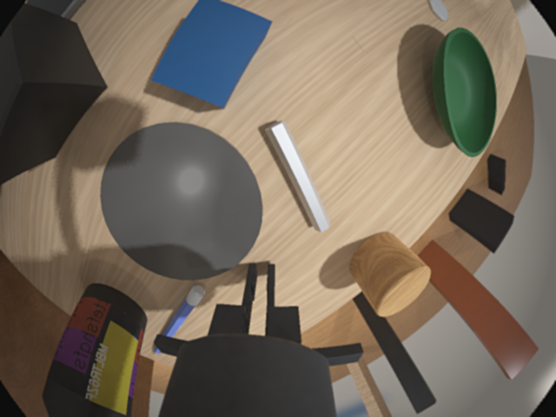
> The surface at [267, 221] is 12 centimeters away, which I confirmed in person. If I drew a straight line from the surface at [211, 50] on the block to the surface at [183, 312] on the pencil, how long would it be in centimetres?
16.4
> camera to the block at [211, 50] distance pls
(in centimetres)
5.8
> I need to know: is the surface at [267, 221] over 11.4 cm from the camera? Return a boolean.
True
